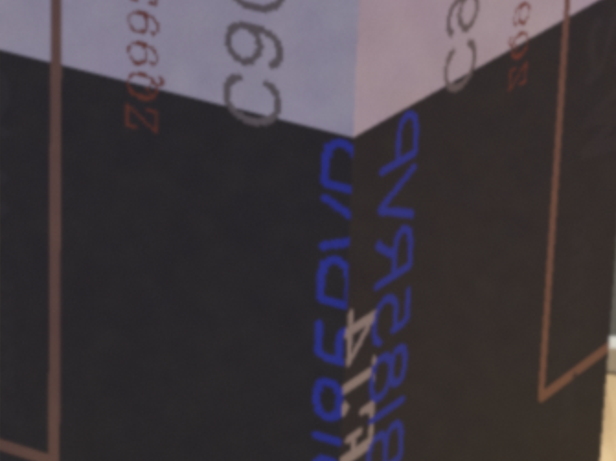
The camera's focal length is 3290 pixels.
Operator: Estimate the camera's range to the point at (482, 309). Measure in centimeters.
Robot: 49.8
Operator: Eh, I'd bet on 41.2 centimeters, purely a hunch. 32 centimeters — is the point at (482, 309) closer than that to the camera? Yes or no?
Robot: No.
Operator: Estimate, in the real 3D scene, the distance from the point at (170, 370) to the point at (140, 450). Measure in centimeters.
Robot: 1.5
